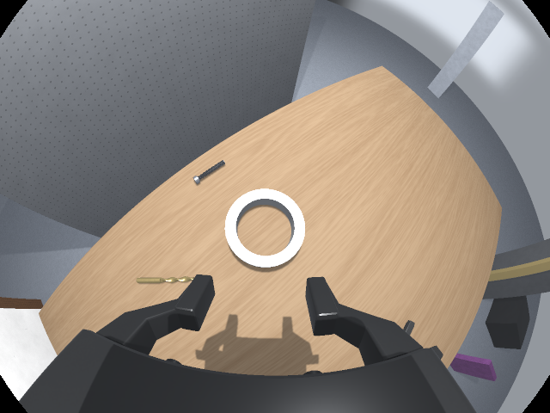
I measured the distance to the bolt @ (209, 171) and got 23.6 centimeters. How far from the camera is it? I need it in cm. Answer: 23.6
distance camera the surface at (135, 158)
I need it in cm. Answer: 46.2
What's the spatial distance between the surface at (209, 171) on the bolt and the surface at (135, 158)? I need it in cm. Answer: 39.8
